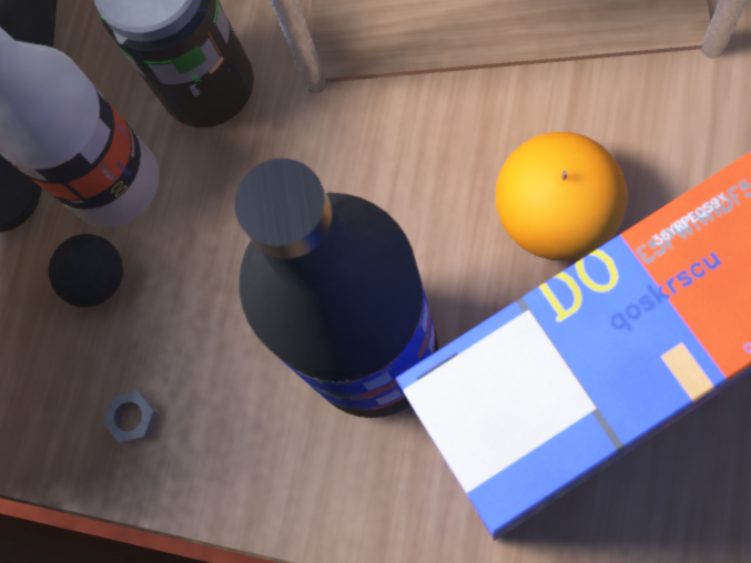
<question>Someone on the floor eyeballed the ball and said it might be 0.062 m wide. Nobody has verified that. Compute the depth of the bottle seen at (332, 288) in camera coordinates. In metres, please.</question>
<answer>Roughly 0.433 m.</answer>
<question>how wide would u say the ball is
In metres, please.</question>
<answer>Roughly 0.042 m.</answer>
